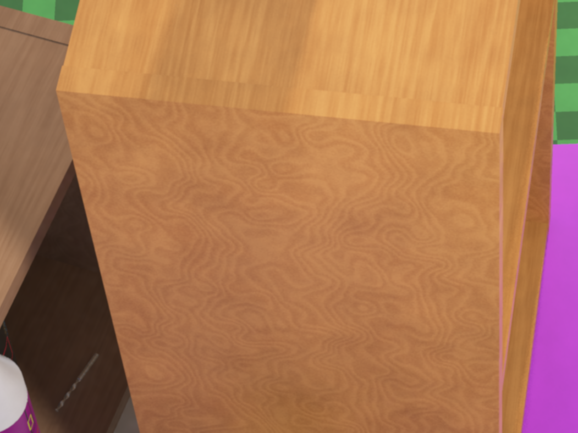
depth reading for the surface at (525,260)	6.5 feet
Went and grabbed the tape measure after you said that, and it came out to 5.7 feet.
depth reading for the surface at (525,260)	5.7 feet
